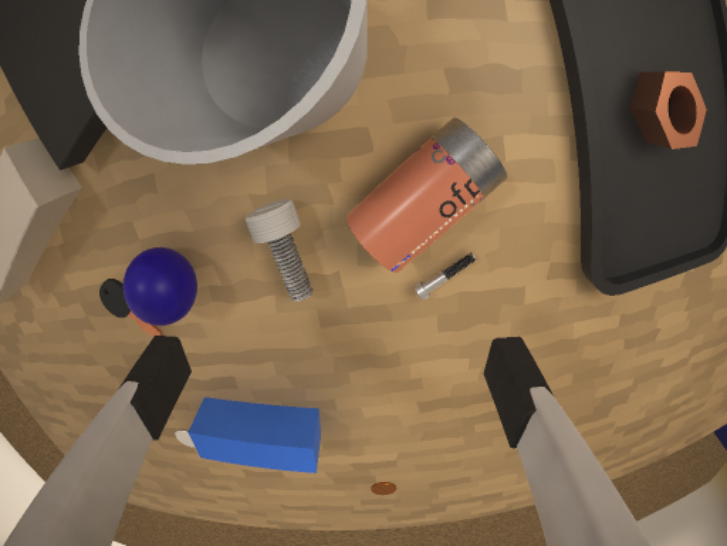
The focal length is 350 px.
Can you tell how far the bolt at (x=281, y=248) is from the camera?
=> Around 15.2 centimetres.
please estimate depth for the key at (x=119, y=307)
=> Around 18.4 centimetres.
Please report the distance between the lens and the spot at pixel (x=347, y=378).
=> Around 20.7 centimetres.
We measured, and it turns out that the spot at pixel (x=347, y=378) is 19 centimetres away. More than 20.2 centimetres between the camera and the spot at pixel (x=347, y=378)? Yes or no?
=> No.
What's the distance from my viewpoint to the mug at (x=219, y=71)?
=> Around 11.8 centimetres.
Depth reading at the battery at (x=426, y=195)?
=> Around 11.5 centimetres.
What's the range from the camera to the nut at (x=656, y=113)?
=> Around 10.2 centimetres.
